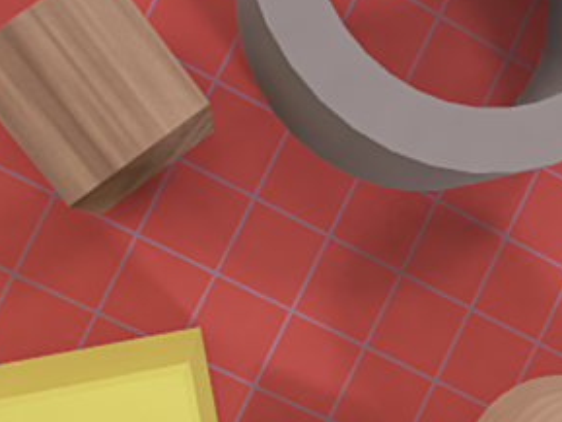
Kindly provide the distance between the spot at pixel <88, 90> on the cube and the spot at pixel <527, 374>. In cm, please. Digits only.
14
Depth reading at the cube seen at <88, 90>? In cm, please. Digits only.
14.1
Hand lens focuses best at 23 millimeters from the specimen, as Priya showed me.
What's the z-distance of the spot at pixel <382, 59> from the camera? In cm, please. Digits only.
18.4
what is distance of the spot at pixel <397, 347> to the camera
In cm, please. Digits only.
18
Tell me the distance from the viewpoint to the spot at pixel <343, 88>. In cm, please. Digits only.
13.3
